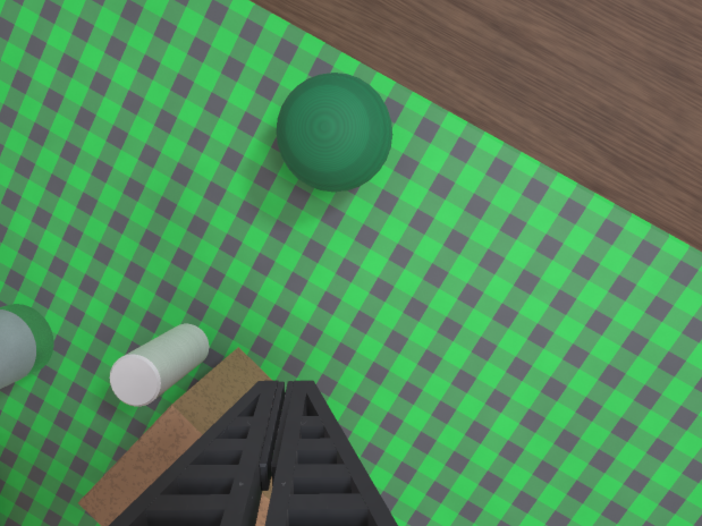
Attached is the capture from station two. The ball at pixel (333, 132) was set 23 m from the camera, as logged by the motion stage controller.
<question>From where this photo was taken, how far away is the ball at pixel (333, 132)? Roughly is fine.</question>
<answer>23 m can't be right. It looks like about 23 centimetres.</answer>
